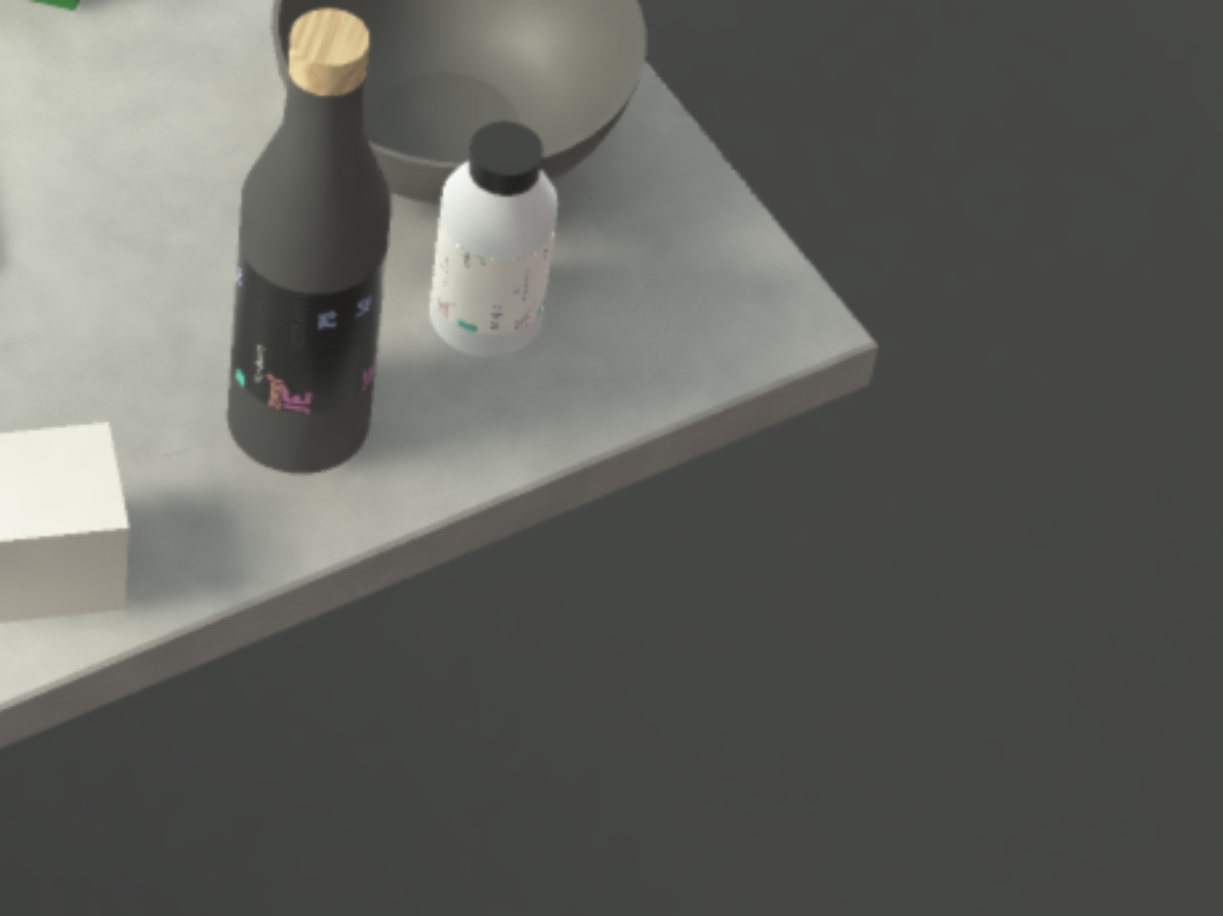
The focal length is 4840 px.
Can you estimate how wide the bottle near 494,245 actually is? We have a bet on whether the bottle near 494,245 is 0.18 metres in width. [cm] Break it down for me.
Distance from the camera ≈ 200.7 cm
Endpoints: (438, 231), (551, 245)
Size in the image = √((551 − 438)² + (245 − 231)²) = 114 px
Real size = distance from the camera × size in the image ÷ focal length = 200.7 × 114 ÷ 4840 = 4.7 cm
